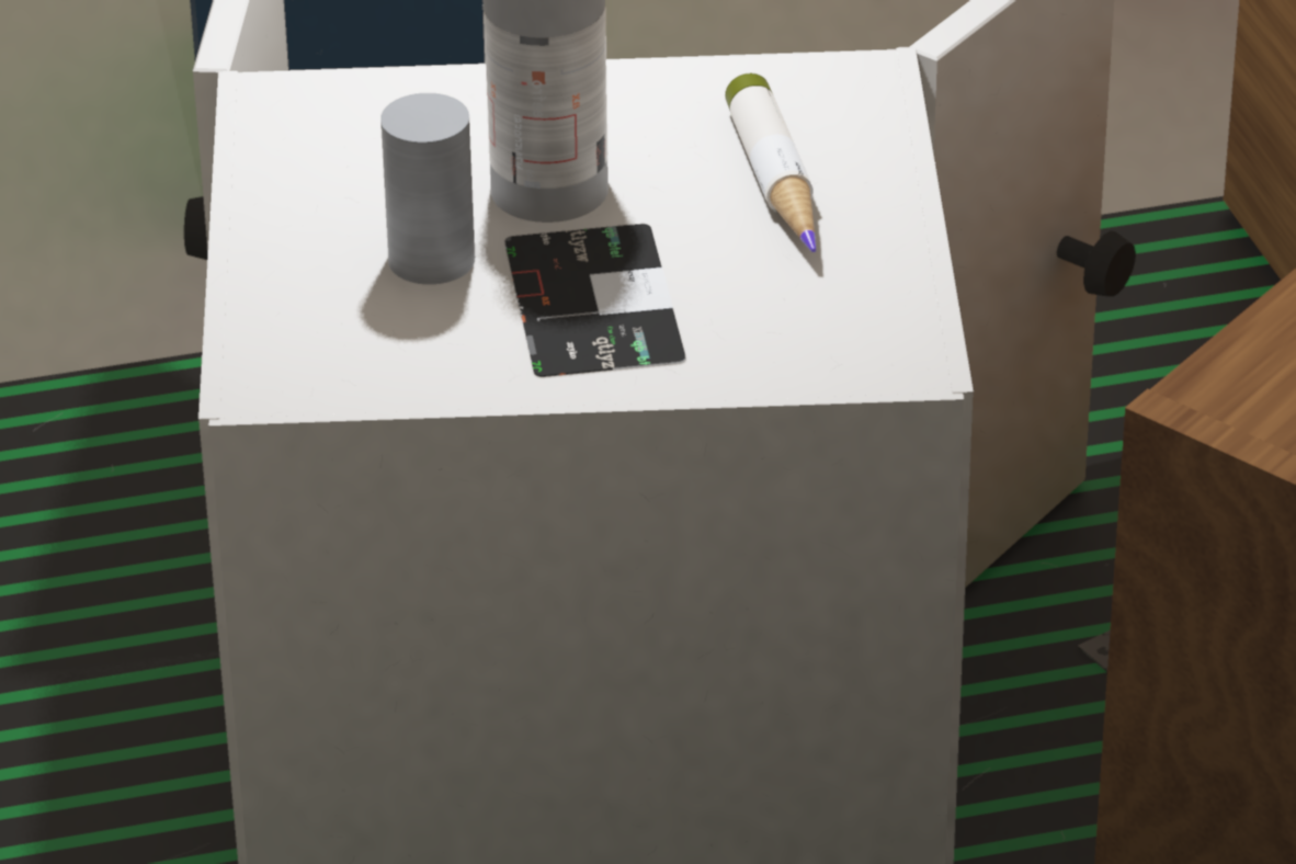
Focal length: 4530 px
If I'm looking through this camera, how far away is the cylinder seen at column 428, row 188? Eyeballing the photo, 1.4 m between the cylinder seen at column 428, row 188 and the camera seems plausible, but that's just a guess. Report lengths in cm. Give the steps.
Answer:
Physical size ~ 3.1 cm
Edge pixels: (384, 190), (472, 186)
Apparent size = sqrt((472 - 384)**2 + (190 - 186)**2) = 88 px
Distance = focal length * physical size / apparent size = 4530 * 3.1 / 88 = 159.6 cm
